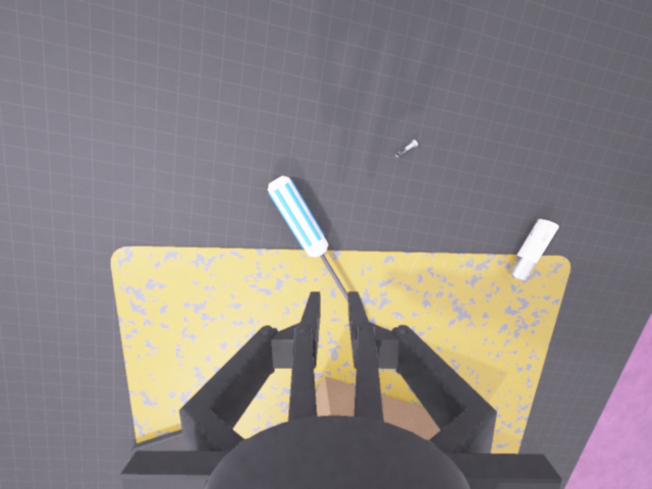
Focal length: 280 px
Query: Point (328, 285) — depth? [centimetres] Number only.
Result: 22.9
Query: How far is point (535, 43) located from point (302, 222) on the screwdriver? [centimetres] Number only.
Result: 20.9
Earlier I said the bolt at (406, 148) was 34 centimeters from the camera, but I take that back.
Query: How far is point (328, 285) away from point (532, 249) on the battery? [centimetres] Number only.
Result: 16.7
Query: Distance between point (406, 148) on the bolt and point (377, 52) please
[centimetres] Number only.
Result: 6.6
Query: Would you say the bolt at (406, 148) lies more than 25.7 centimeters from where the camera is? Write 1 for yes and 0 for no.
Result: 0
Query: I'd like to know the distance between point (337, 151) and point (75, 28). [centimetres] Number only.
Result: 17.5
